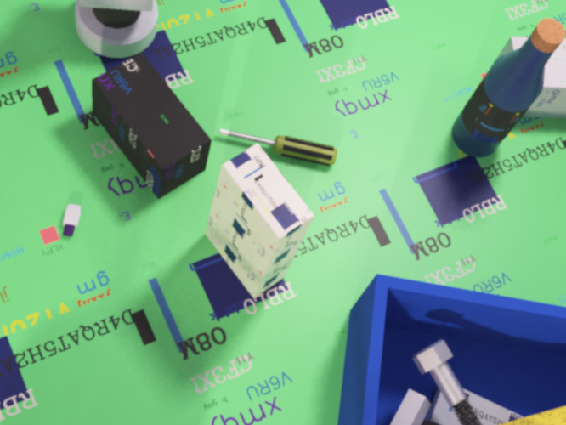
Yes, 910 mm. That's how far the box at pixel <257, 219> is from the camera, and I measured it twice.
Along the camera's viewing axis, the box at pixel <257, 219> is 910 mm out.
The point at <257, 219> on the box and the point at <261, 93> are 273 mm apart.
